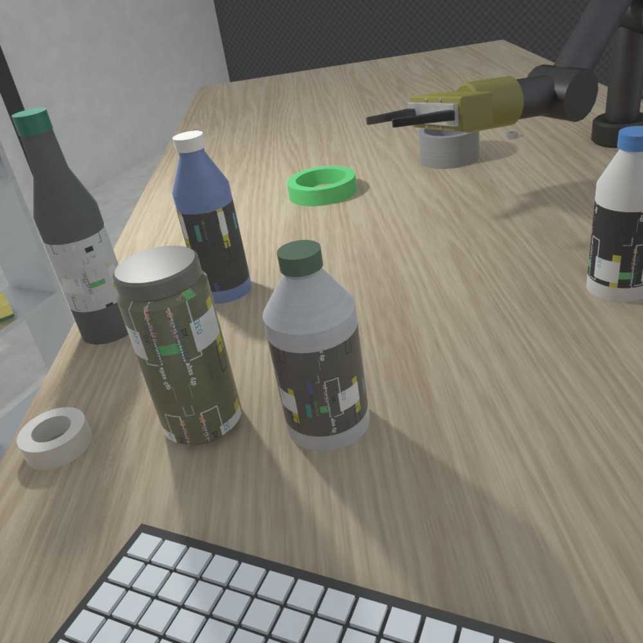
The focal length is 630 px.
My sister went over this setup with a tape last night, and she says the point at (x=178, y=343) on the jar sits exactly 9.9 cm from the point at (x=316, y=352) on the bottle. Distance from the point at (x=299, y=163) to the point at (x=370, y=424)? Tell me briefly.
Straight line: 68.9 cm.
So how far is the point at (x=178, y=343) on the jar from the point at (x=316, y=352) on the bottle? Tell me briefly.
It comes to 9.9 cm.
